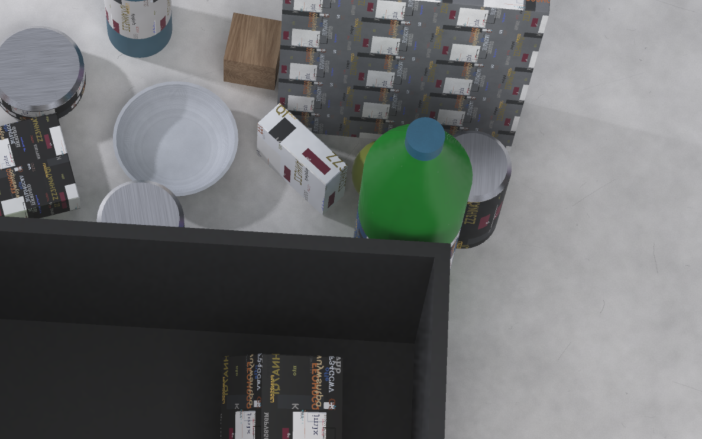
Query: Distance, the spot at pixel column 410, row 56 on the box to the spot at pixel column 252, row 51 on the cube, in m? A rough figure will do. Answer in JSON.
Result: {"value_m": 0.2}
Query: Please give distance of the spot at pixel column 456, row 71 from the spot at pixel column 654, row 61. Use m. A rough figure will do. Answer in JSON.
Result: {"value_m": 0.3}
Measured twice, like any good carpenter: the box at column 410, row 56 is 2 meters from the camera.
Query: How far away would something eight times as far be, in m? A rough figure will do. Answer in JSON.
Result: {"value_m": 16}
